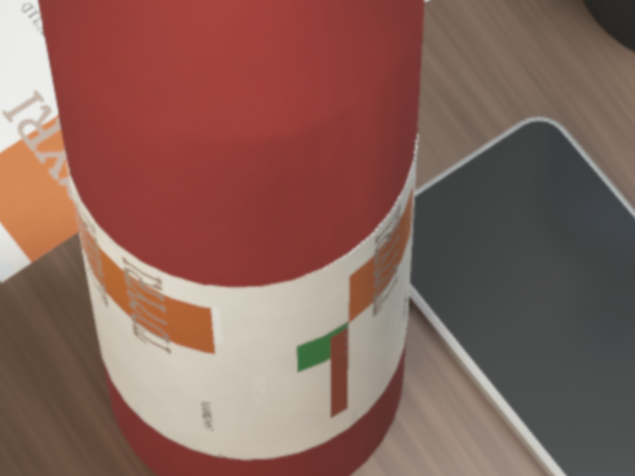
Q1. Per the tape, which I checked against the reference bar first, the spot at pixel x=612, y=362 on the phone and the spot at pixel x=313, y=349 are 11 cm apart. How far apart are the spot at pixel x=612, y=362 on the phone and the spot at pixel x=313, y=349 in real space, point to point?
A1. 11 cm.

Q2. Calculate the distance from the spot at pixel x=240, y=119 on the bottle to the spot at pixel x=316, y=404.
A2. 13.4 cm.

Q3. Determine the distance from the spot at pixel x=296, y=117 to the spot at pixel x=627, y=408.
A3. 19.7 cm.

